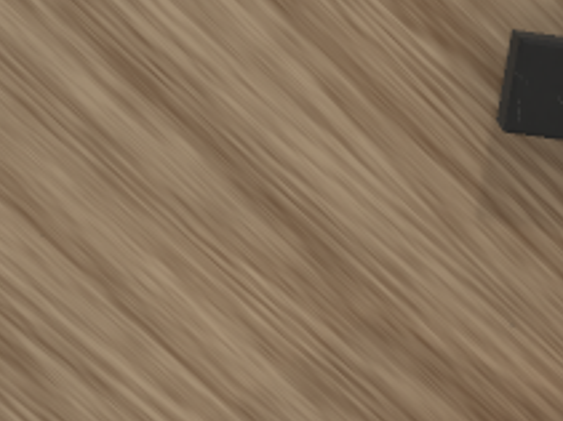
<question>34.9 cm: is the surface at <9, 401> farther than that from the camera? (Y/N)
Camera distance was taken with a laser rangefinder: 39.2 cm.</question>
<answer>Y</answer>
